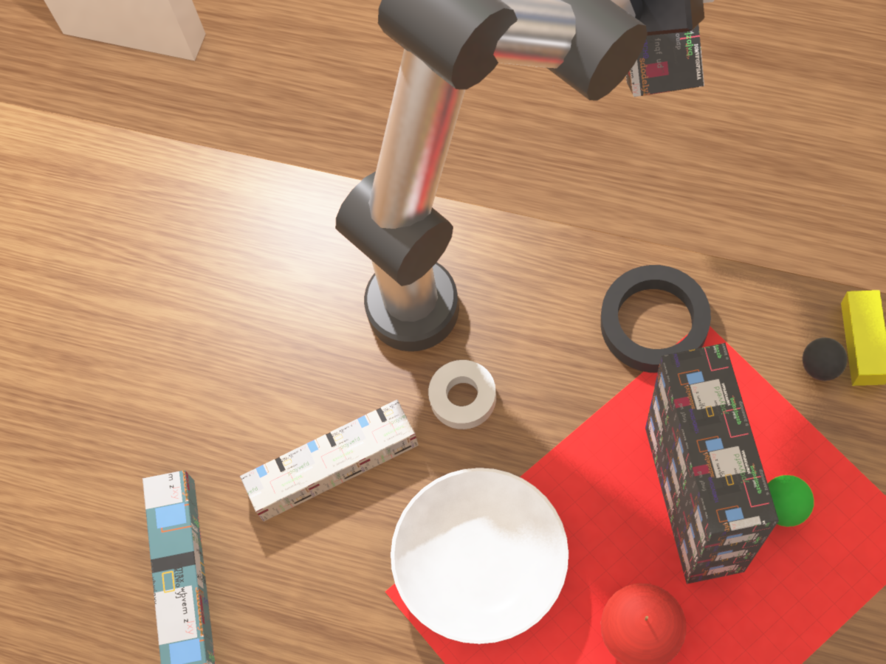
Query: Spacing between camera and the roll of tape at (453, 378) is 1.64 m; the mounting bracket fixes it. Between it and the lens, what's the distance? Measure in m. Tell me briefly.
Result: It's 1.64 meters away.
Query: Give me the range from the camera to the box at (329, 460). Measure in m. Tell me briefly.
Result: The camera is 1.59 meters from the box at (329, 460).
